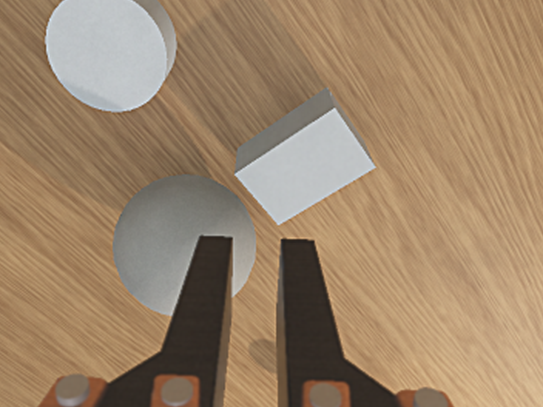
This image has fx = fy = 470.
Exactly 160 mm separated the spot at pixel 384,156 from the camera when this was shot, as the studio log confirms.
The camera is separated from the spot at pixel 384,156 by 160 mm.
